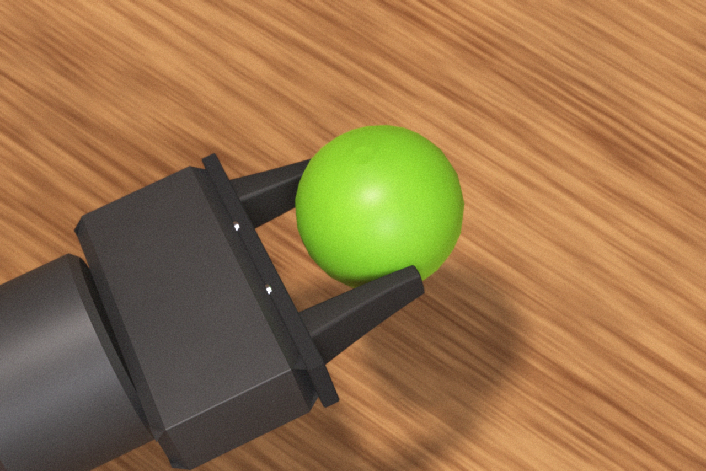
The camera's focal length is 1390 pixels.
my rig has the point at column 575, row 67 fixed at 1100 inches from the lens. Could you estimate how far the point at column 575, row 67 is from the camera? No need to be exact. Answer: I think there's been a mix-up: it looks like 25 inches, not 1100 inches.
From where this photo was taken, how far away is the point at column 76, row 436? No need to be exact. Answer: The point at column 76, row 436 sits about 18 inches away.
